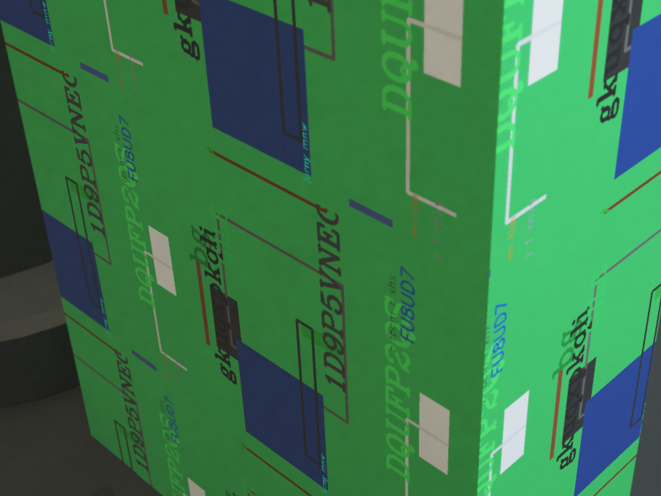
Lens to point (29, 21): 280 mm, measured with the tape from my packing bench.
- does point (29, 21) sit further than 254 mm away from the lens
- yes
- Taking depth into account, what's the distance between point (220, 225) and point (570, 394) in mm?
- about 86 mm
